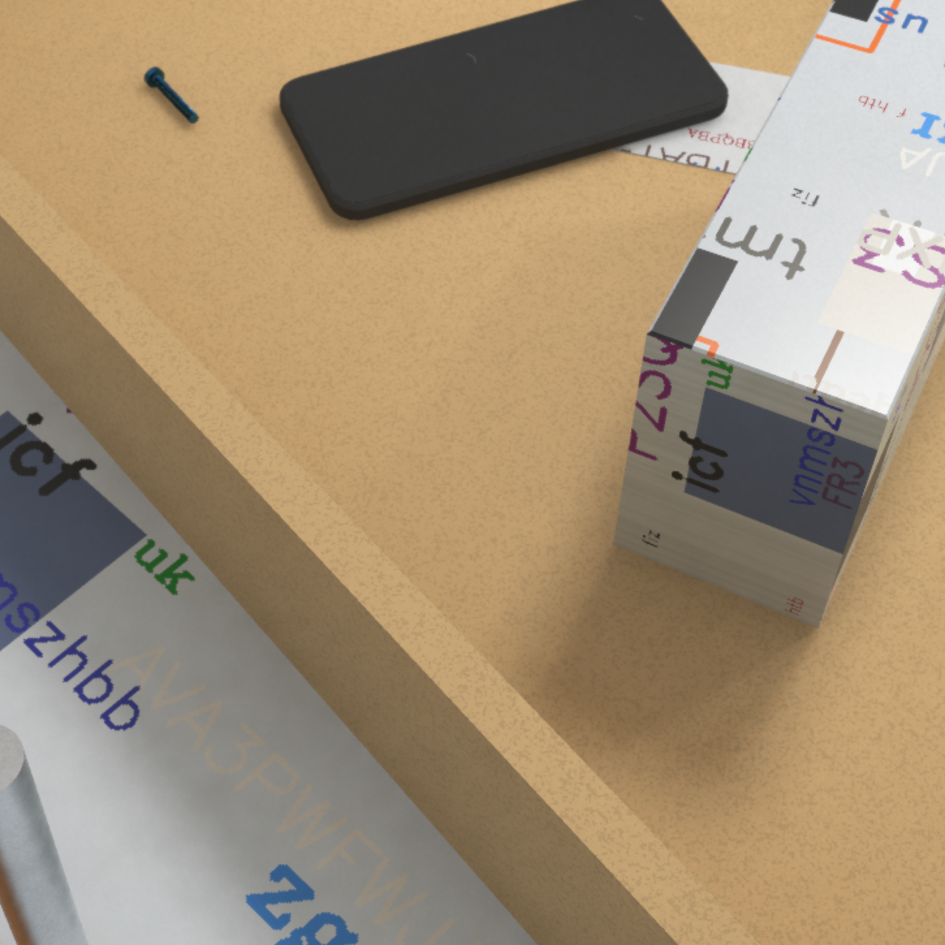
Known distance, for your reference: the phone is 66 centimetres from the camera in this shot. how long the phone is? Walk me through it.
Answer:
Depth ≈ 66.0 cm (from the question)
Endpoints: (304, 156), (694, 44)
Apparent size = √((694 − 304)² + (156 − 44)²) = 406 px
Focal length ≈ 1840 px
Actual size = depth × apparent size ÷ focal length = 66.0 × 406 ÷ 1840 = 14.6 cm
